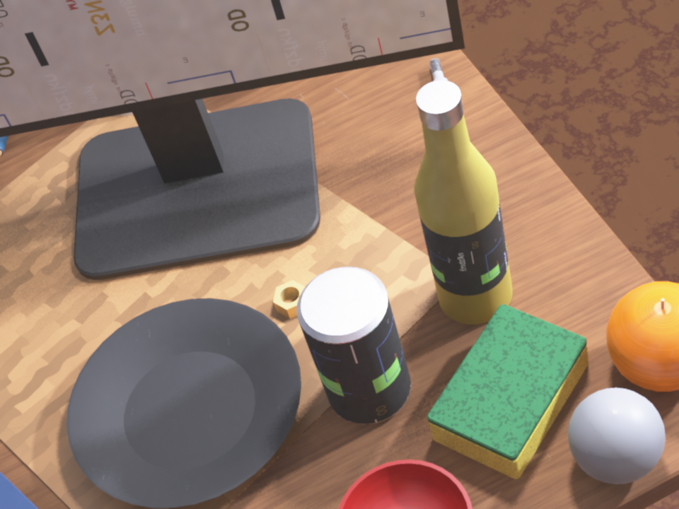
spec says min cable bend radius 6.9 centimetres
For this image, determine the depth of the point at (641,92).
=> 228.8 centimetres
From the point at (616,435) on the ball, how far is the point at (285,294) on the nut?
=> 31.8 centimetres
